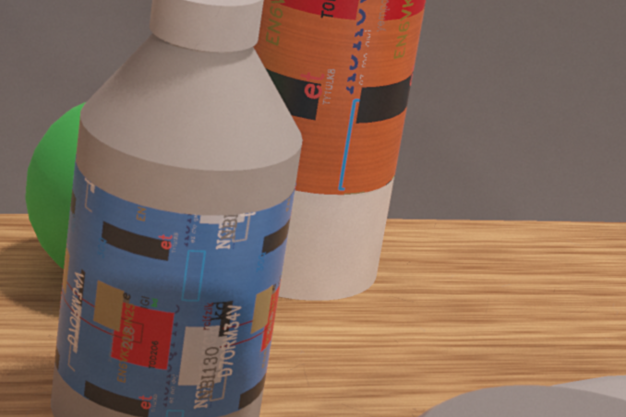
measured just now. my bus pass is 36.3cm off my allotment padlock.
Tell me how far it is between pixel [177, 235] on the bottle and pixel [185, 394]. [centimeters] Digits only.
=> 5
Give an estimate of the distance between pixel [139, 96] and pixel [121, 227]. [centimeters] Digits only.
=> 3.6
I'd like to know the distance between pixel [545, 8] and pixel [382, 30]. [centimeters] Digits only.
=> 276.1
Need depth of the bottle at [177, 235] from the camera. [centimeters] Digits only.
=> 51.2
